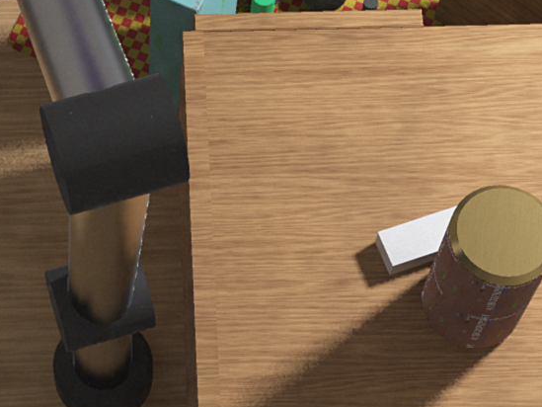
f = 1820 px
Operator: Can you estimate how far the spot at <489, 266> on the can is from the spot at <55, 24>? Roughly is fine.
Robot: 32 cm
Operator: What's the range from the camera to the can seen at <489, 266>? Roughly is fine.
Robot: 110 cm
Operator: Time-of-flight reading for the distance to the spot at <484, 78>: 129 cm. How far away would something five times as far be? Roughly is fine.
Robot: 645 cm
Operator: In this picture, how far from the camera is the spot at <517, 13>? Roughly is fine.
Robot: 143 cm
